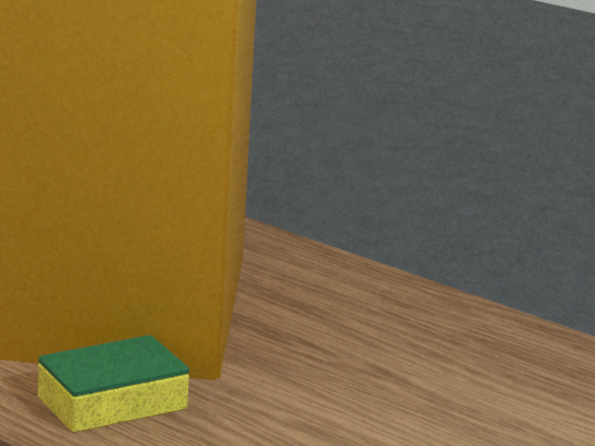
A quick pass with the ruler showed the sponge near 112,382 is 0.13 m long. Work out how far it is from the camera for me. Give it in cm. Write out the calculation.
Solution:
Real span = 13.0 cm (from the question)
Edges: (39, 397), (189, 369)
Apparent span = sqrt((189 - 39)^2 + (397 - 369)^2) = 153 px
Focal length: about 1840 px
Depth = focal length * real span / apparent span = 1840 * 13.0 / 153 = 156.3 cm
